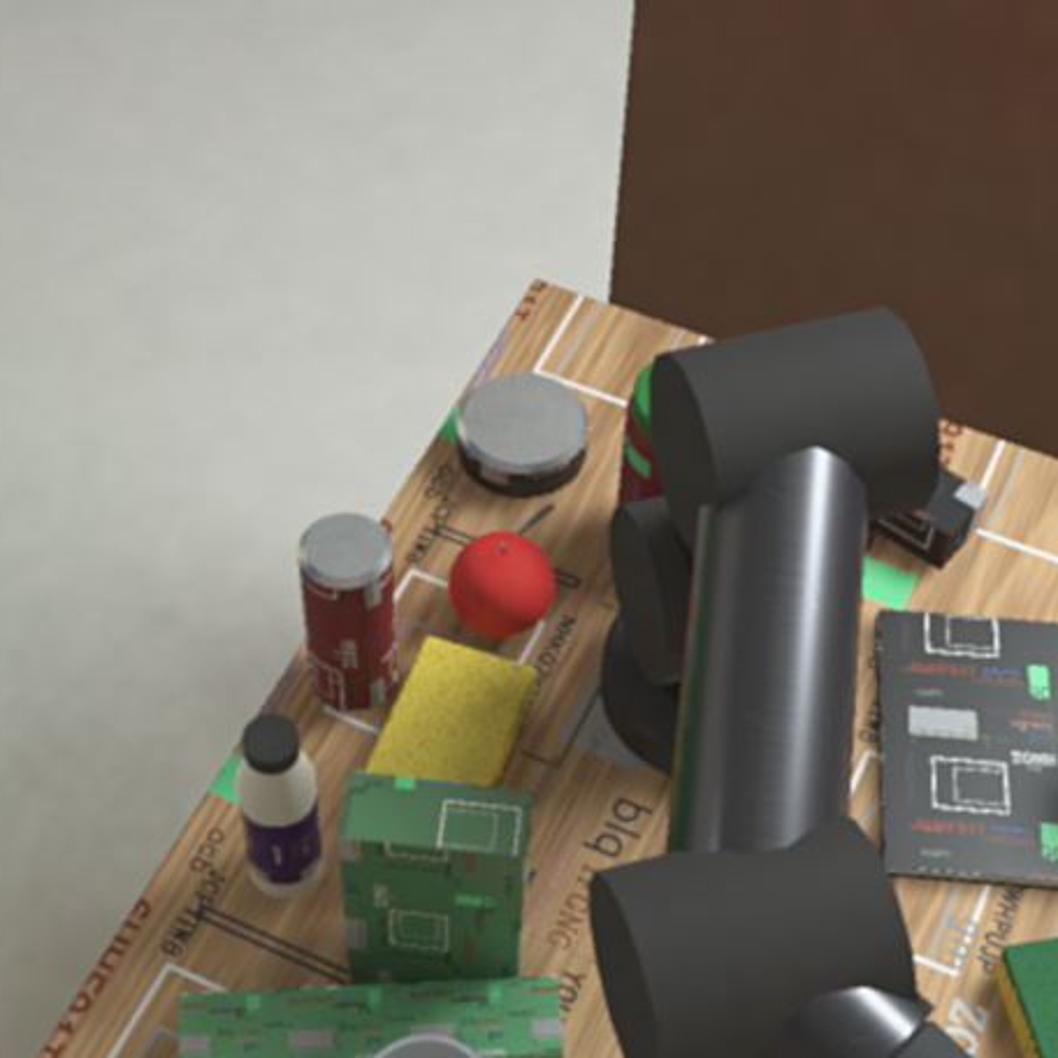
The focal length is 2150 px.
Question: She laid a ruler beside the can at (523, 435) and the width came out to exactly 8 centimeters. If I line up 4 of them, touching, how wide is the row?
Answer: 32 centimeters

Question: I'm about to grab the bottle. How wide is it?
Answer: 4 centimeters

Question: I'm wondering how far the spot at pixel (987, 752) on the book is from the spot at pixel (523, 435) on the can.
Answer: 34 centimeters

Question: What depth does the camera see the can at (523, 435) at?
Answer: 132 centimeters

